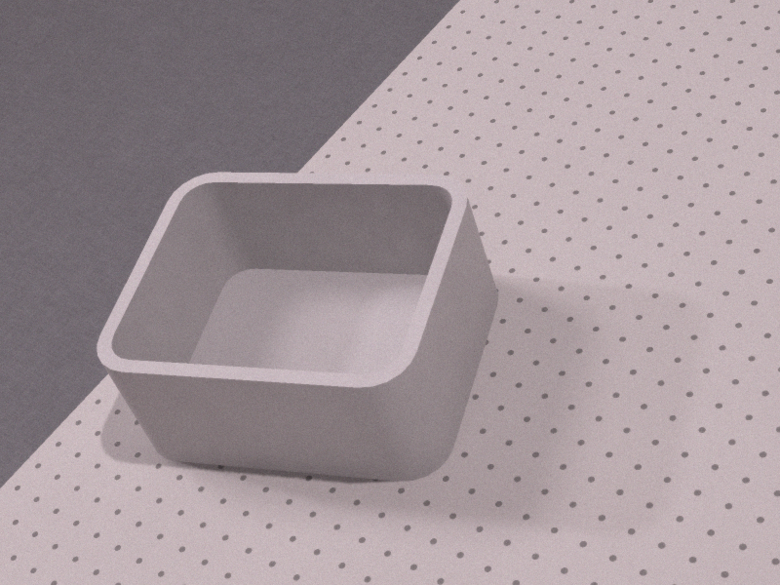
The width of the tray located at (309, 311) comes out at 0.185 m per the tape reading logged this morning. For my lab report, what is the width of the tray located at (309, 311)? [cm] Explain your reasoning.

Physical span ≈ 18.5 cm (from the question)
So the width is 18.5 cm.
